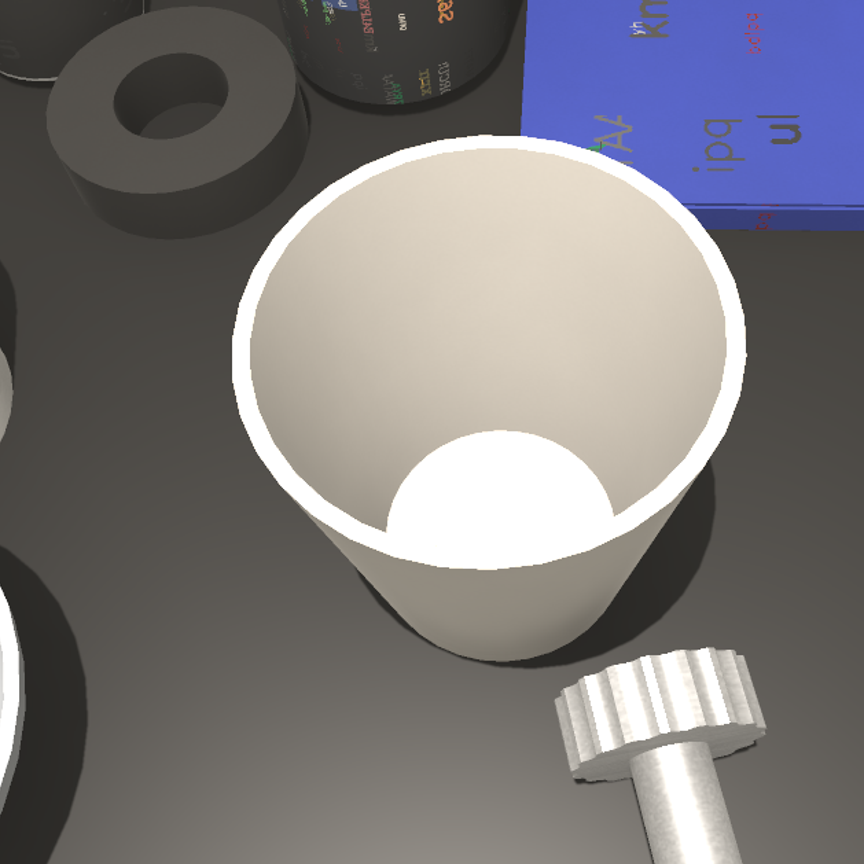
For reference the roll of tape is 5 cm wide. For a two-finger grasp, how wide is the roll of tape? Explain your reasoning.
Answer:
Physical size: about 5.0 cm (your figure)
Answer: 5.0 cm
